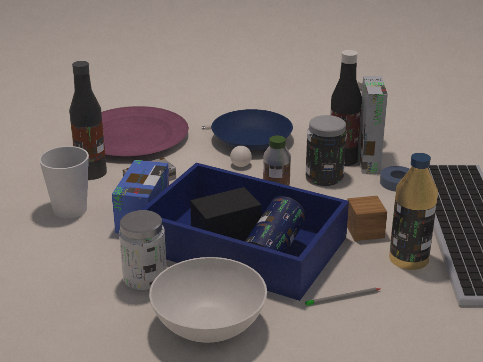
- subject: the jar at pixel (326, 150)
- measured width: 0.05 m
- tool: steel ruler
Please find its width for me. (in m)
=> 0.05
